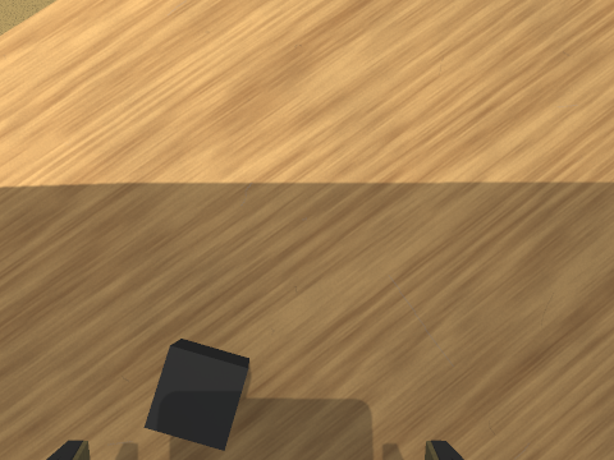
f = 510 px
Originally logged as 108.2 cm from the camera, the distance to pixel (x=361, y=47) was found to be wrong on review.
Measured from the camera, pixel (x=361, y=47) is 21.4 cm away.
